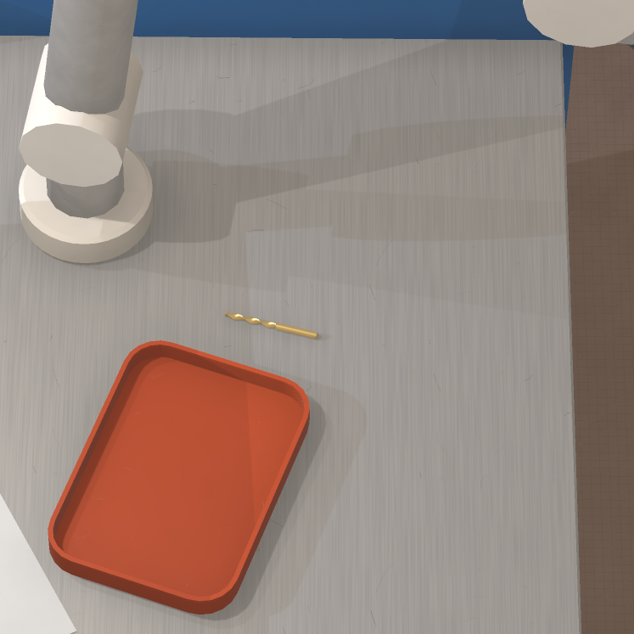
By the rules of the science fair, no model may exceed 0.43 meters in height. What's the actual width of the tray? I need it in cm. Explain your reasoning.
Distance ≈ 347.5 cm
Opposite edges: (88, 437), (270, 515)
Size in pixels = √((270 − 88)² + (515 − 437)²) = 198 px
Focal length ≈ 4470 px
Actual size = distance × size in pixels ÷ focal length = 347.5 × 198 ÷ 4470 = 15.4 cm
